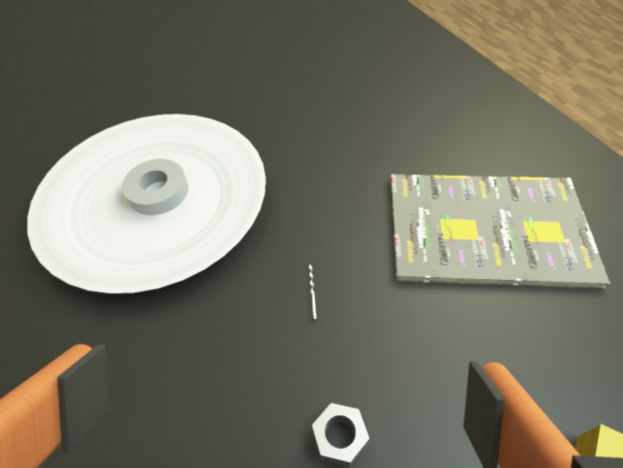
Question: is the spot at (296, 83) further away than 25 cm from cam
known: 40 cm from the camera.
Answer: Yep

